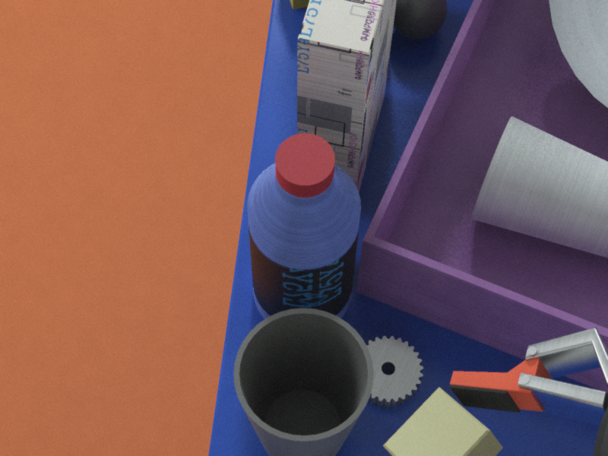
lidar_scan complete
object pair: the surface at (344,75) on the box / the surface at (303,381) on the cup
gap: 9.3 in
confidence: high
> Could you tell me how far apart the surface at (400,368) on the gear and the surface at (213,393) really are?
46.2 in.
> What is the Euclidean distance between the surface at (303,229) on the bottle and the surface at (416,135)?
6.2 in.
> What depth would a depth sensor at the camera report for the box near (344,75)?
32.1 in.
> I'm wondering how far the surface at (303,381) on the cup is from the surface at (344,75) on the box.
9.3 in.
